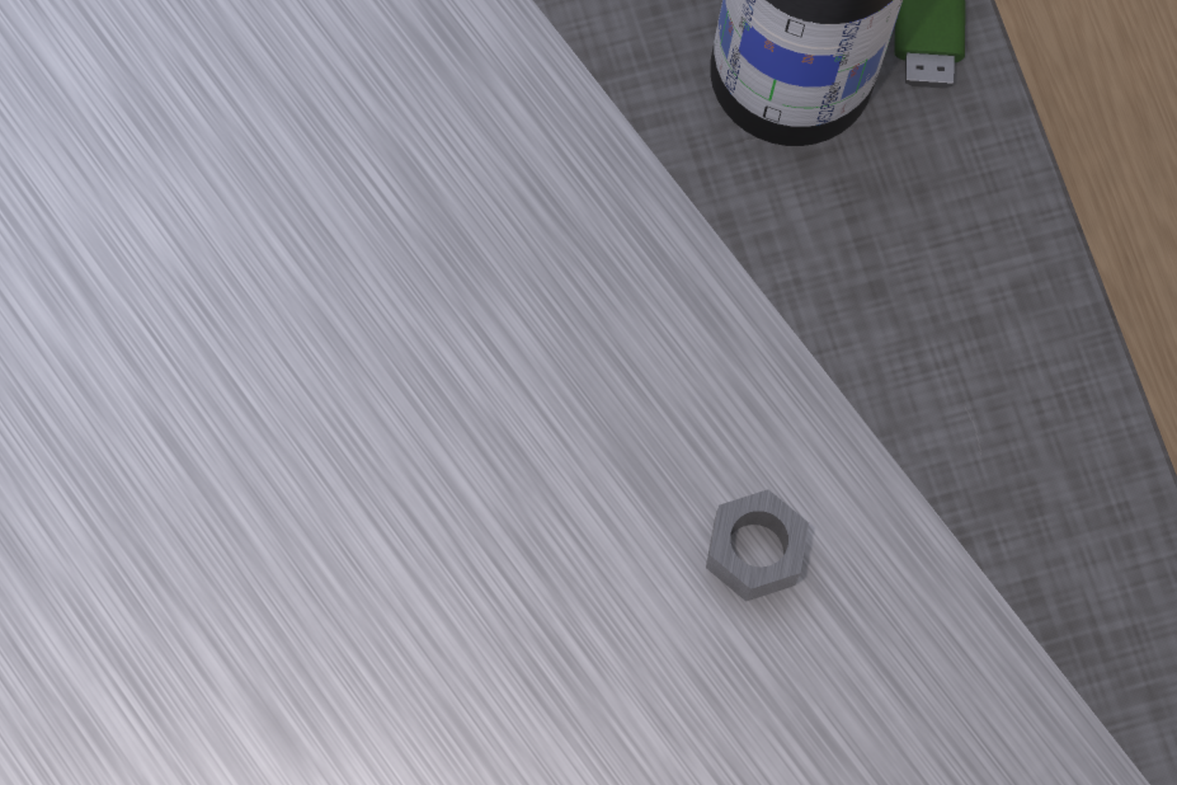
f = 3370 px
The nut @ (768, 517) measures 2.6 centimeters across.
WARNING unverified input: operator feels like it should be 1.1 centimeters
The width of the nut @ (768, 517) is 2.6 centimeters.
